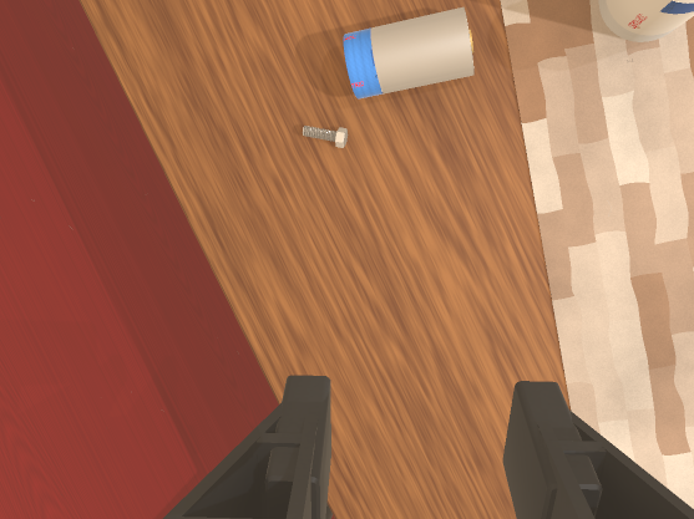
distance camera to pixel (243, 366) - 87 cm
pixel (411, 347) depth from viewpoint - 34 cm
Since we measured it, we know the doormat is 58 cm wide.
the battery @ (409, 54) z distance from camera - 29 cm
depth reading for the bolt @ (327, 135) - 33 cm
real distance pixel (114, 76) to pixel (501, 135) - 74 cm
